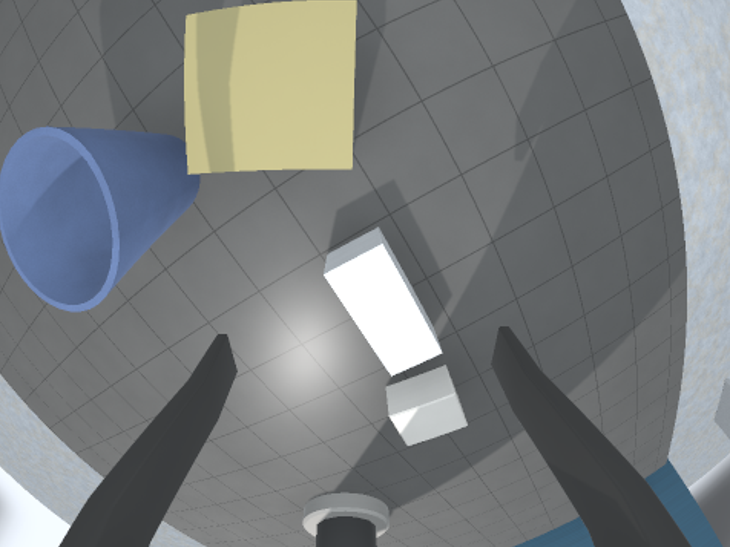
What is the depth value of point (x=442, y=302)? Approximately 215 millimeters.
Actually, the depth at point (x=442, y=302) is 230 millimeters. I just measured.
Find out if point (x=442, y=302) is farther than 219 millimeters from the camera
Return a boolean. True
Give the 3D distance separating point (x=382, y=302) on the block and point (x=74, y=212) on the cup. It comes to 176 millimeters.
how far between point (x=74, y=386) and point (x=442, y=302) I get 357 millimeters.
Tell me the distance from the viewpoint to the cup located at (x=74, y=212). The camera is 140 millimeters from the cup located at (x=74, y=212).
